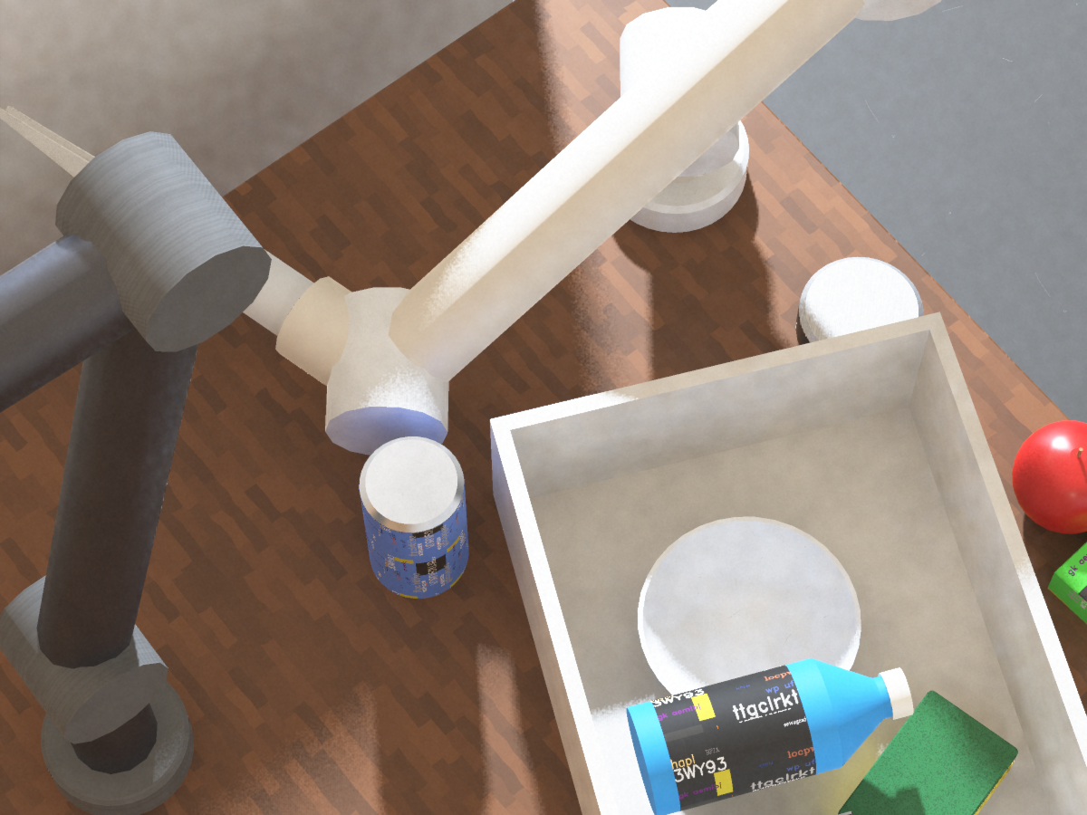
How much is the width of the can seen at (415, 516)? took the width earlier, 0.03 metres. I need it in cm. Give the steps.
Physical size ~ 3.0 cm (your figure)
Answer: 3.0 cm
